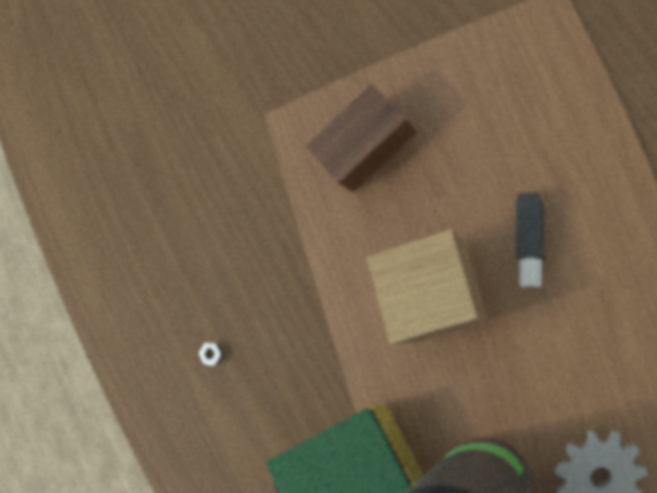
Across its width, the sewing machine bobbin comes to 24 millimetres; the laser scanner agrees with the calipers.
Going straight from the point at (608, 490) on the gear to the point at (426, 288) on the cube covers 146 millimetres.
